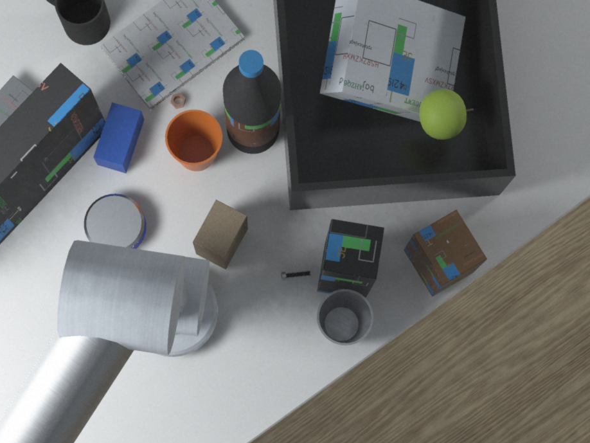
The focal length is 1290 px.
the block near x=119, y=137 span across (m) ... 0.05
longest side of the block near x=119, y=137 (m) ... 0.09
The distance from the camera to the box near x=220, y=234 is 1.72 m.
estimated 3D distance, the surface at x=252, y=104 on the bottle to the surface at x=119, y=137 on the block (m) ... 0.25
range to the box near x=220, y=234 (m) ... 1.72
